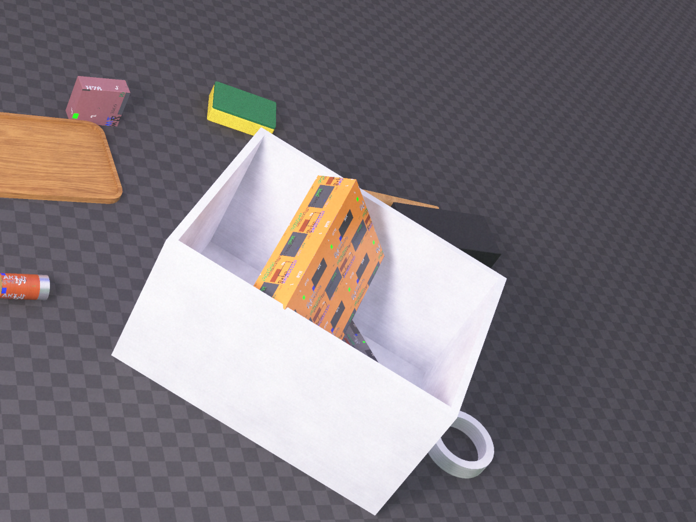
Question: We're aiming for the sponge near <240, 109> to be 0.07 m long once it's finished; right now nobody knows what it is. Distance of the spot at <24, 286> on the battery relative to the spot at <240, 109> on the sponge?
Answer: The distance is about 0.59 m.

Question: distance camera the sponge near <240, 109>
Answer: It's 1.87 m away.

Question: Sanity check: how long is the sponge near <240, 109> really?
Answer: Maybe 0.12 m.

